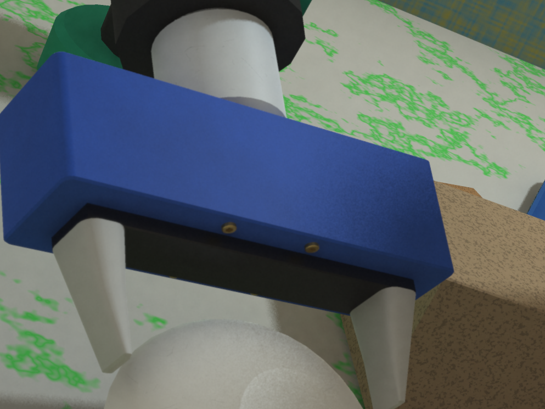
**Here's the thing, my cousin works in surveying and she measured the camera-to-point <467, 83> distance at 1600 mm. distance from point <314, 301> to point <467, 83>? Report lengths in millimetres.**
Straight line: 913 mm.

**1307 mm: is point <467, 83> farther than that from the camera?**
Yep.

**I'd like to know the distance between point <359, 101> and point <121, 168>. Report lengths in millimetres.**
I get 786 mm.

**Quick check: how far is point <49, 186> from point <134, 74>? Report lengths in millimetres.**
75 mm

